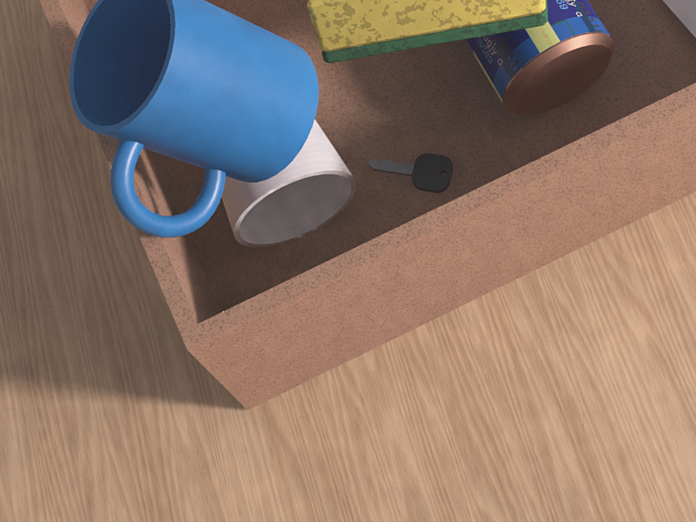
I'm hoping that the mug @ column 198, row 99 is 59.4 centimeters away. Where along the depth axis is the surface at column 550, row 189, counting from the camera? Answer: 53.5 centimeters
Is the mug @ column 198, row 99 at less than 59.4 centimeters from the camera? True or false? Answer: True
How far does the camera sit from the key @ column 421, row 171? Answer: 65.1 centimeters
